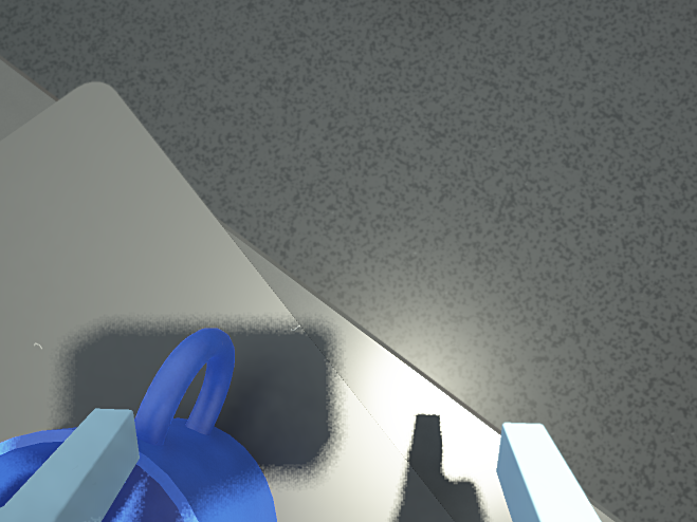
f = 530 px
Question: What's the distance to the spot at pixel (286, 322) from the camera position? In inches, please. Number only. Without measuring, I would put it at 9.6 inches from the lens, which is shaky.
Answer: 8.8

